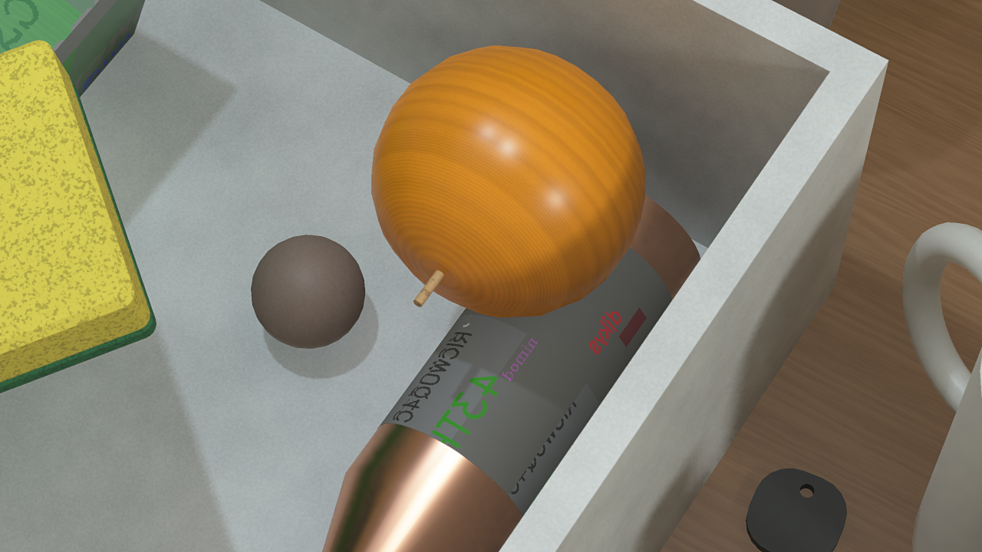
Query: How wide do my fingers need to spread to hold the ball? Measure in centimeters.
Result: ~3.1 cm
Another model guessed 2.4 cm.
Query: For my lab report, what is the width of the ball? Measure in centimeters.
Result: ~3.1 cm
